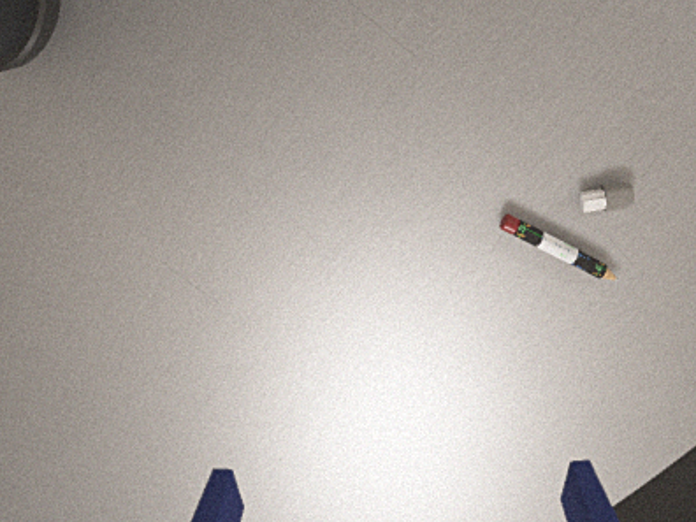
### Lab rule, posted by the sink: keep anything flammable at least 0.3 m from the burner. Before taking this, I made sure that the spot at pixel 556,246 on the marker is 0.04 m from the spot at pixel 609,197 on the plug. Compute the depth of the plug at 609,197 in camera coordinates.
0.27 m.

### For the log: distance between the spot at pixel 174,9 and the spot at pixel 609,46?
Straight line: 0.22 m.

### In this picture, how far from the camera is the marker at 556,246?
0.28 m.

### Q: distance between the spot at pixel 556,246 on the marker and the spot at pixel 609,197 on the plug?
Based on your figure, 0.04 m.

